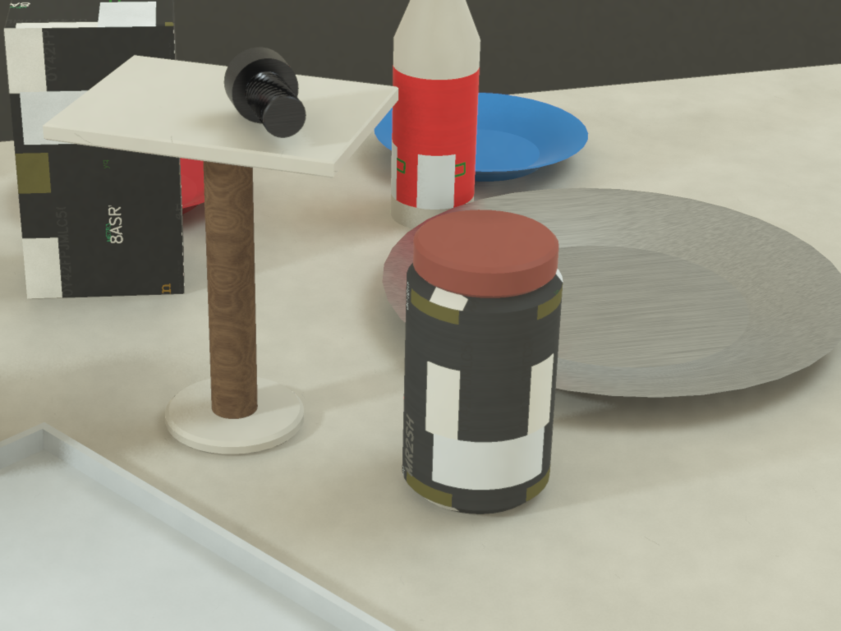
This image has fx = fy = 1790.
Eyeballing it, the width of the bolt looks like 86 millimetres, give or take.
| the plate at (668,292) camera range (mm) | 1045 |
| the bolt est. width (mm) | 30 |
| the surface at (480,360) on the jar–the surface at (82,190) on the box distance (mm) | 310 |
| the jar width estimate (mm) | 70 |
